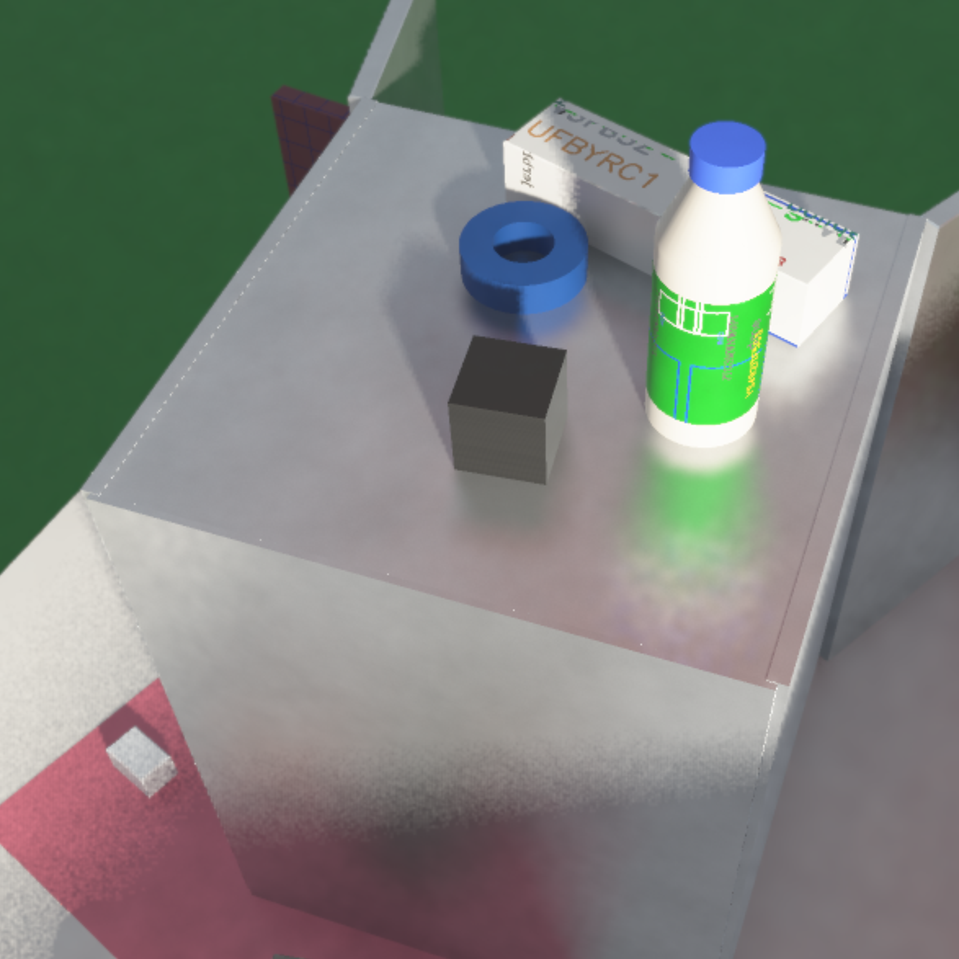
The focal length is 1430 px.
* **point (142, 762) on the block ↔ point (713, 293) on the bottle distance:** 616 millimeters
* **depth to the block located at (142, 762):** 1024 millimeters
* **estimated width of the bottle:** 52 millimeters
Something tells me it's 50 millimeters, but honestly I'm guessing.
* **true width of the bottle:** 52 millimeters
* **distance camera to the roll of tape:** 716 millimeters
